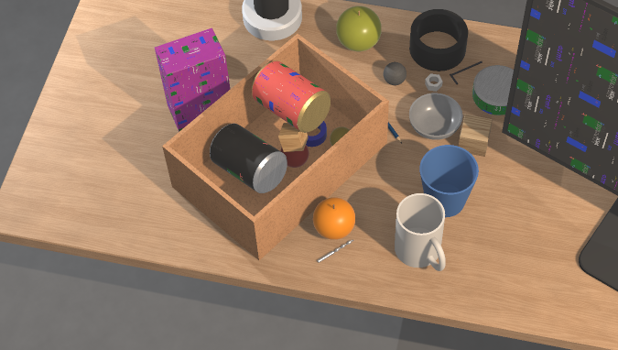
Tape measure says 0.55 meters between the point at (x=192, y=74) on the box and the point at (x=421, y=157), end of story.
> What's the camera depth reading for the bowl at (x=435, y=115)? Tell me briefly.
That's 2.78 meters.
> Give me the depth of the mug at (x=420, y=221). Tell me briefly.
It's 2.6 meters away.
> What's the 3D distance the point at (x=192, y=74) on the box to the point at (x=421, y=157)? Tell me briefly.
You said it's 0.55 meters.
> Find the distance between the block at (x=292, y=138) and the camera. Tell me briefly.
That's 2.62 meters.
